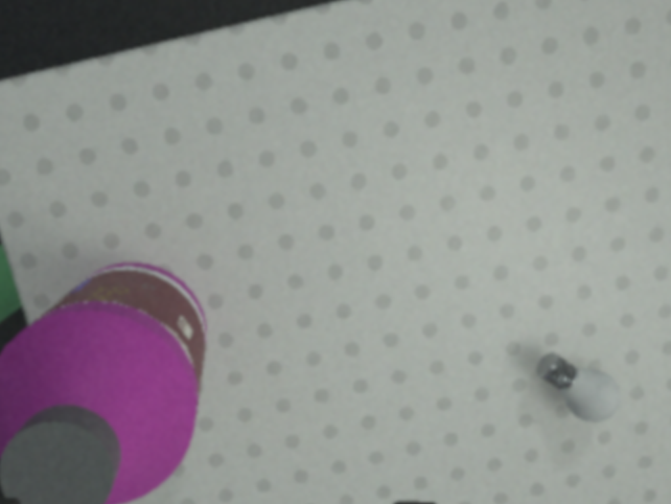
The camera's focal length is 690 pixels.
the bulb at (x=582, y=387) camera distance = 13.3 inches
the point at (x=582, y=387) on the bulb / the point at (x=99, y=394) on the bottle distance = 9.3 inches
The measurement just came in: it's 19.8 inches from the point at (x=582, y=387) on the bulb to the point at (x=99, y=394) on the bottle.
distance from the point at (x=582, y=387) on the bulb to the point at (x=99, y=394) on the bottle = 19.8 inches
